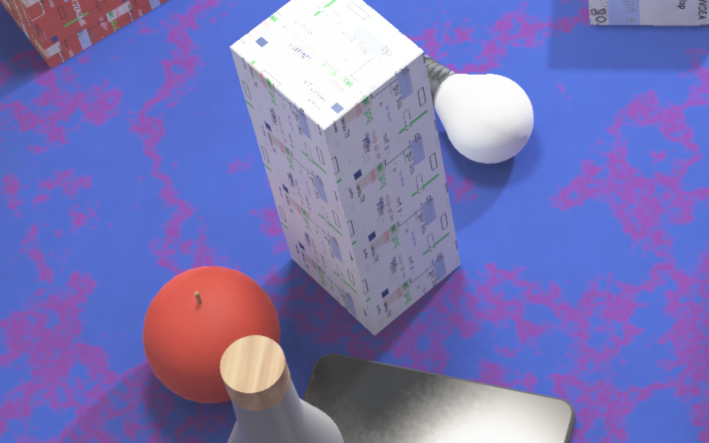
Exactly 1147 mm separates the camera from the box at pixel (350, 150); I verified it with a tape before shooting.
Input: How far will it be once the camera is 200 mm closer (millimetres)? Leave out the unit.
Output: 947
